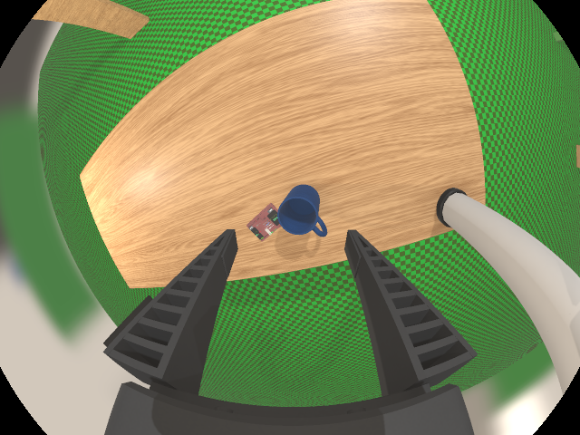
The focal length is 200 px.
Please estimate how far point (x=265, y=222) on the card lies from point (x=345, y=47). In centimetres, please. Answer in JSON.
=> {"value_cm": 41.7}
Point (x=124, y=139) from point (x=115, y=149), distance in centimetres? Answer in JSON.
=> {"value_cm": 6.6}
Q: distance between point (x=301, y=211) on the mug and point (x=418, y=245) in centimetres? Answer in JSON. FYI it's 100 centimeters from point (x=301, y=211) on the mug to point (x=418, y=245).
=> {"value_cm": 100}
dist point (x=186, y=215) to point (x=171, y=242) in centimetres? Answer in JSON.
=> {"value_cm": 12.2}
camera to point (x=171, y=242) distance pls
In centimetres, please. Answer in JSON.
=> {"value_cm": 53.4}
